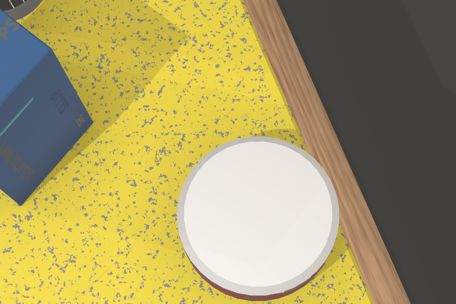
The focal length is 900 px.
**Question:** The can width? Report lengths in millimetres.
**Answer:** 84 mm

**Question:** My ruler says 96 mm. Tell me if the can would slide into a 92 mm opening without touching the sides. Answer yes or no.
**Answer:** no

